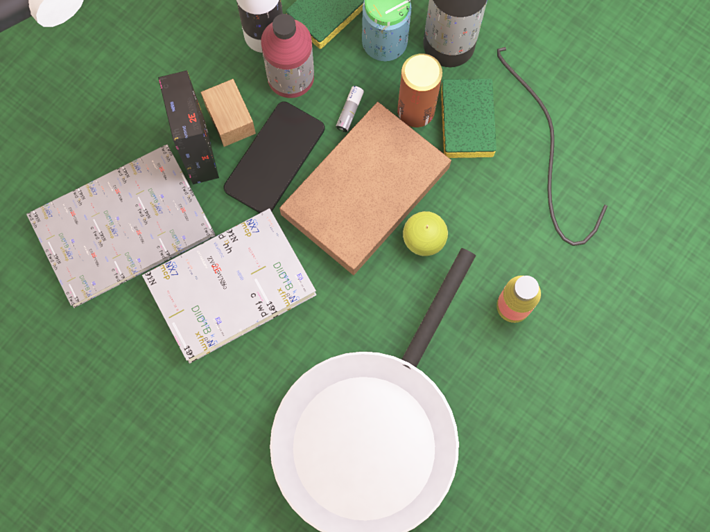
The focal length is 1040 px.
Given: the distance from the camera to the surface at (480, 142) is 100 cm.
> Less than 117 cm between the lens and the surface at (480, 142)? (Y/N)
Y
